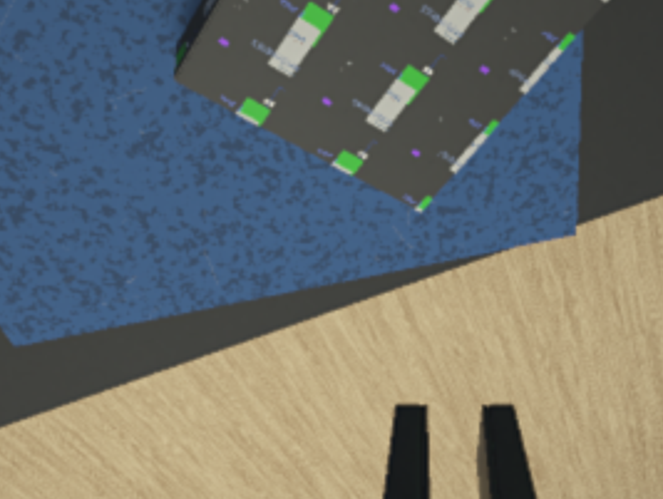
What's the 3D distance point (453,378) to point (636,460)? roughly 0.593m
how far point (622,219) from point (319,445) roughly 0.769m
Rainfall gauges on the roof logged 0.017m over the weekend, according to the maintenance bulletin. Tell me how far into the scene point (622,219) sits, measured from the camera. roughly 1.365m
